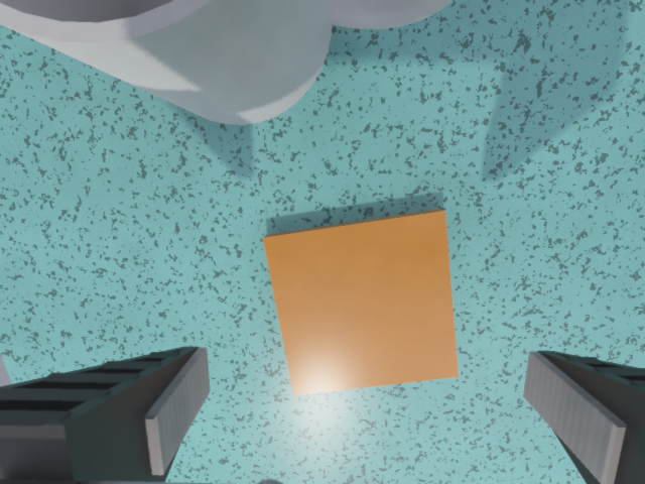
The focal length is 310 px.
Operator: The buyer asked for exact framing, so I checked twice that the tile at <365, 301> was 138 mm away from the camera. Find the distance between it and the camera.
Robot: 138 mm from the camera.
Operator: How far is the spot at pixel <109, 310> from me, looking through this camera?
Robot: The camera is 152 mm from the spot at pixel <109, 310>.
